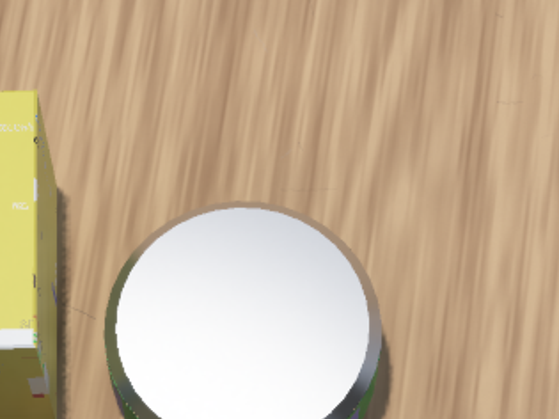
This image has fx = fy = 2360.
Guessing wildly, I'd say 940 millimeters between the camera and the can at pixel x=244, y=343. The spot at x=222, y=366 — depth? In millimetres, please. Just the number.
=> 711
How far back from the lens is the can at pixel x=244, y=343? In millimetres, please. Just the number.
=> 714
